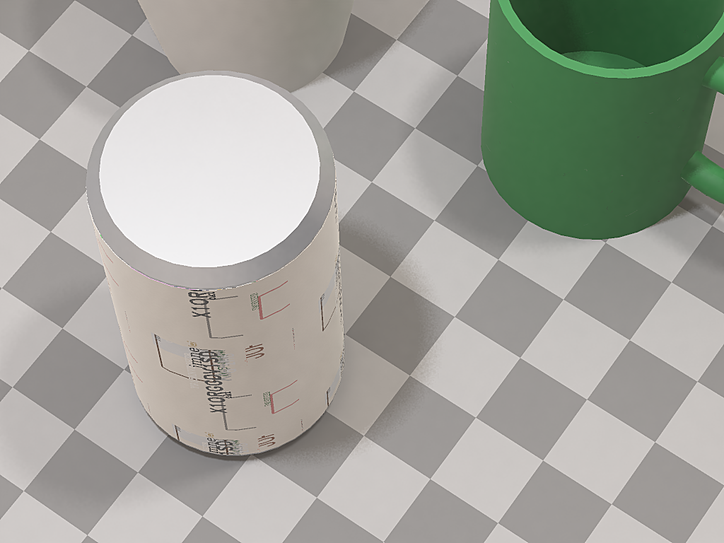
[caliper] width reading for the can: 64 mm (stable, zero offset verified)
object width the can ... 64 mm
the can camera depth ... 572 mm
